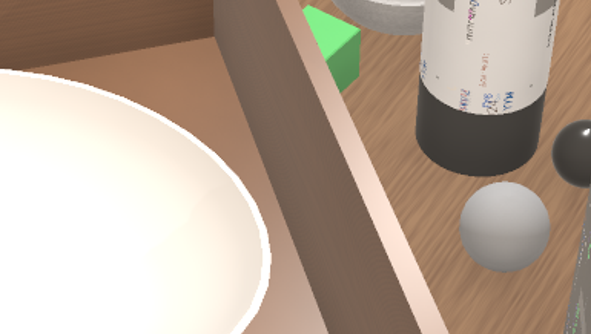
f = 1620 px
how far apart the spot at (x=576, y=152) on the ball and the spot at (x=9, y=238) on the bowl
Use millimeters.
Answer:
263
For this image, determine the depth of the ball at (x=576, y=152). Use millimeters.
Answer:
734
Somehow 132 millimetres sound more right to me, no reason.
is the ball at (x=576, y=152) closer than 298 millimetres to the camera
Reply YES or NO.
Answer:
NO
